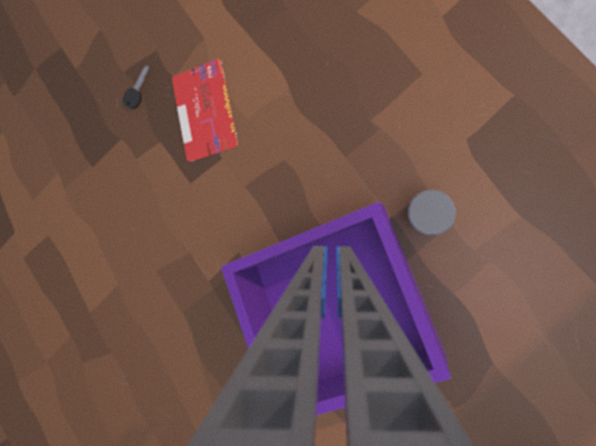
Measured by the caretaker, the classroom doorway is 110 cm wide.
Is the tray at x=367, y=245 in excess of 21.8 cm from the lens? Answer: Yes.
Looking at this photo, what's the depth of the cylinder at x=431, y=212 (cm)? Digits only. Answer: 22.2
